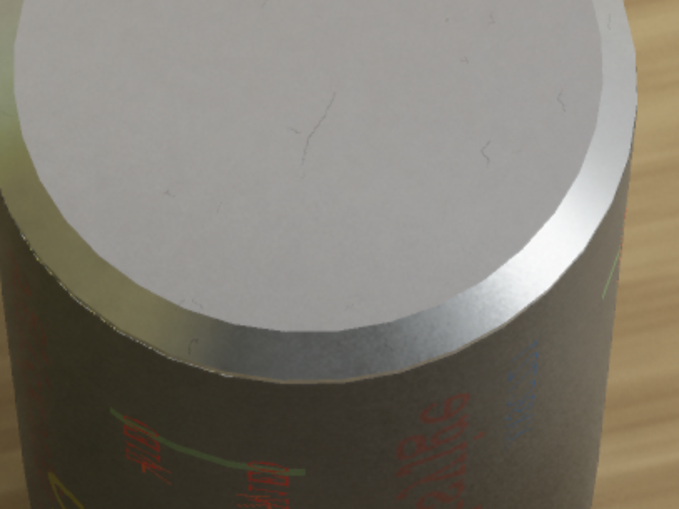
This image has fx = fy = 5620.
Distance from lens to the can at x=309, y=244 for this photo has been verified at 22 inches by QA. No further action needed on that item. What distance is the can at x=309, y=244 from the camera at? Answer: 22 inches
